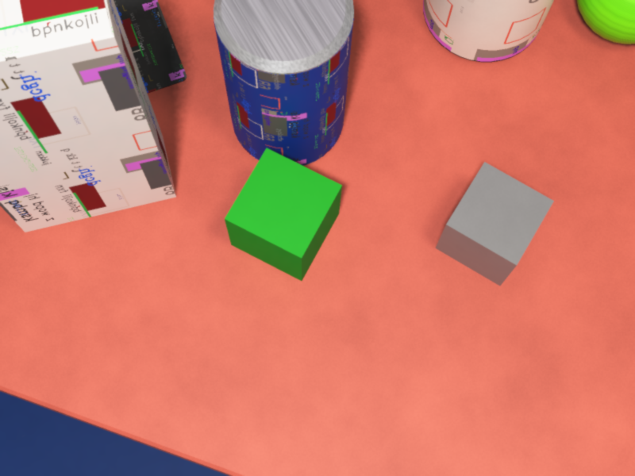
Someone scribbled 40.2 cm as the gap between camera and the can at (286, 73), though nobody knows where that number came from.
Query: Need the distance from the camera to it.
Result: 41.4 cm
